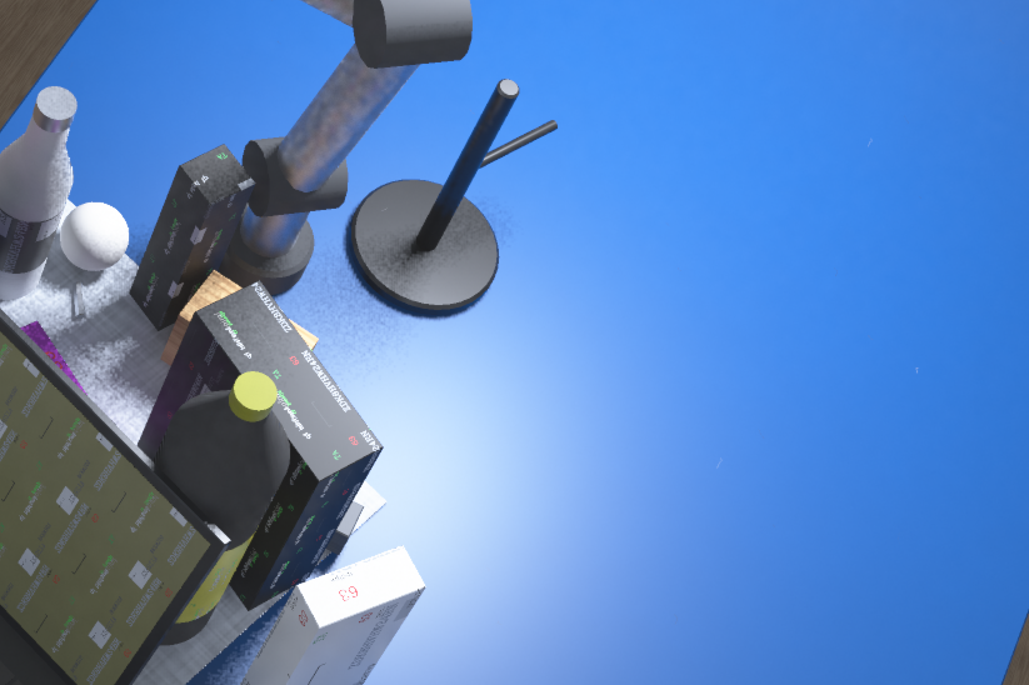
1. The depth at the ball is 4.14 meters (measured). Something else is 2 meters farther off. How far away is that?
6.14 meters
